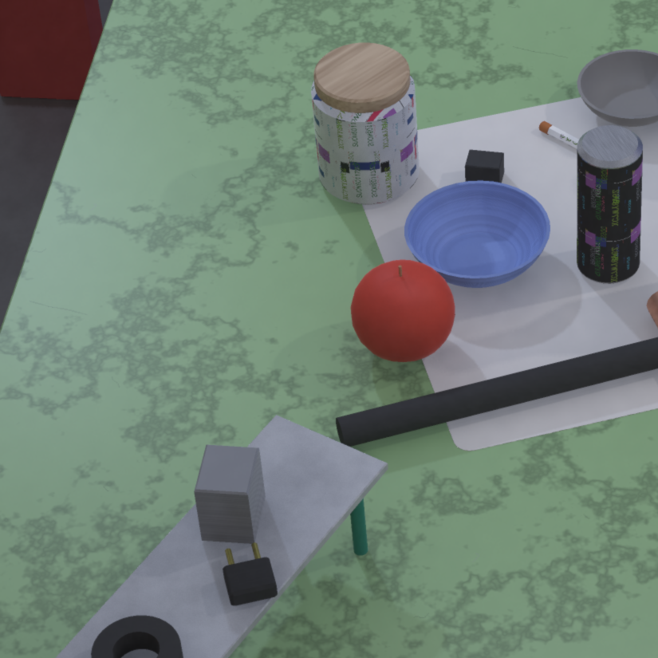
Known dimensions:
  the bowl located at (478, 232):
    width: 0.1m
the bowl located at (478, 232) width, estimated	0.1m
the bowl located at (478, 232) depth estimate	1.74m
